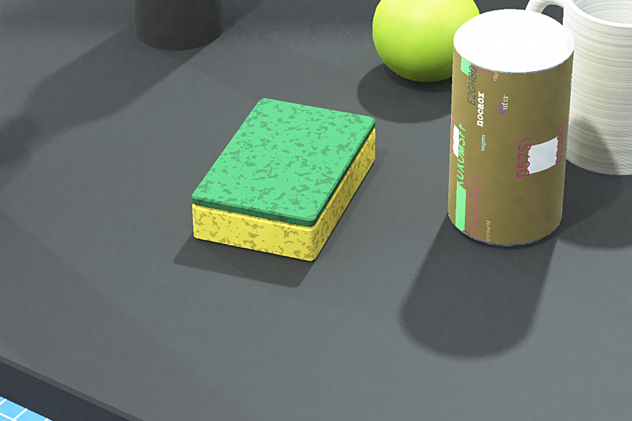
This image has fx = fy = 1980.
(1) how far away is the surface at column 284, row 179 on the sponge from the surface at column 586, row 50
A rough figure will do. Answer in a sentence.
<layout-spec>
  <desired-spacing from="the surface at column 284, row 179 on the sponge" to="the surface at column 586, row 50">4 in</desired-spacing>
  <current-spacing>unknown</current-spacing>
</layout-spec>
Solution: The 3D distance between the surface at column 284, row 179 on the sponge and the surface at column 586, row 50 comes to 8 in.
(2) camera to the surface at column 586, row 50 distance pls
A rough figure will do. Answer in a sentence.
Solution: The surface at column 586, row 50 sits 45 in from the camera.
